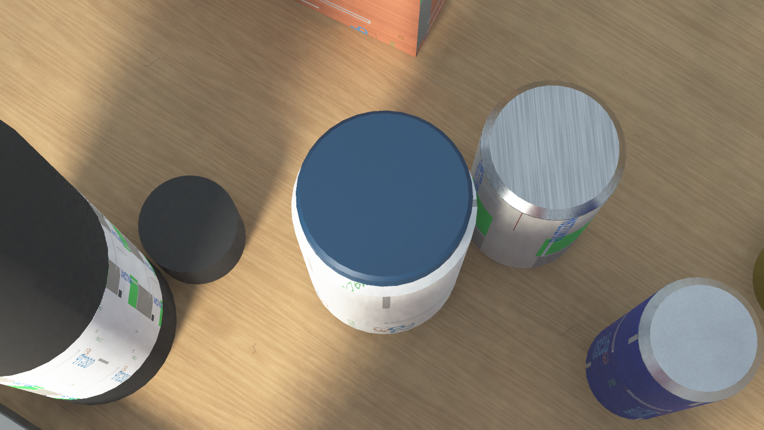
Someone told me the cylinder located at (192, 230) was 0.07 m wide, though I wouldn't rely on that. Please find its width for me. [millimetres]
Approximately 60 mm
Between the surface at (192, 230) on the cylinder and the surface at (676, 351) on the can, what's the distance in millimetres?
Approximately 254 mm
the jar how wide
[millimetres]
Approximately 80 mm
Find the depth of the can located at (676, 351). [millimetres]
Approximately 466 mm
